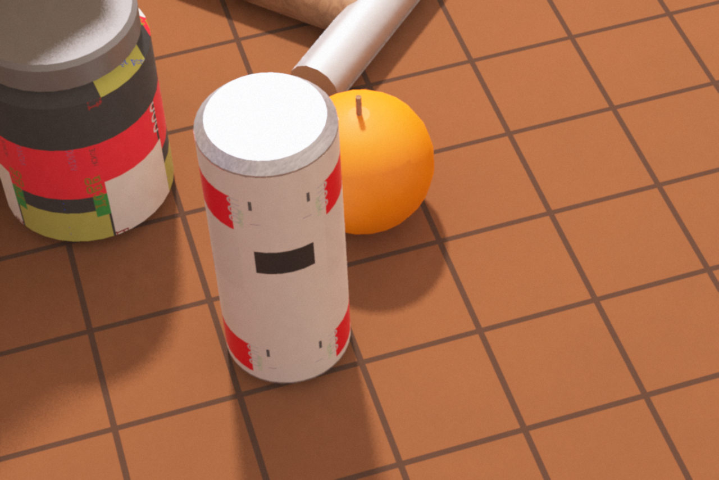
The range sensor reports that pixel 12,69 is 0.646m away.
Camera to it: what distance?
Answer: 0.646m
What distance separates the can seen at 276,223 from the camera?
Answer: Around 0.591m
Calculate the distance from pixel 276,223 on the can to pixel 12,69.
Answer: Around 0.137m
